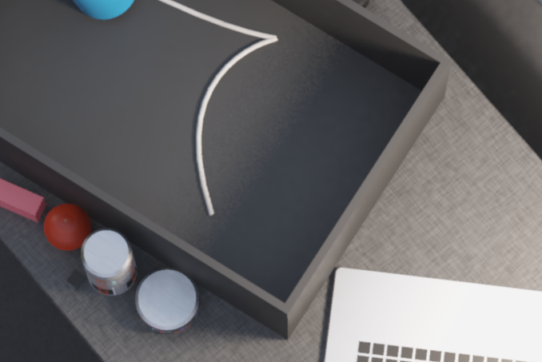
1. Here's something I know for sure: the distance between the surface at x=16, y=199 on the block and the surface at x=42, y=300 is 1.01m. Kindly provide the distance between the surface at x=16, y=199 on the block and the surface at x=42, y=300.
1.01m.
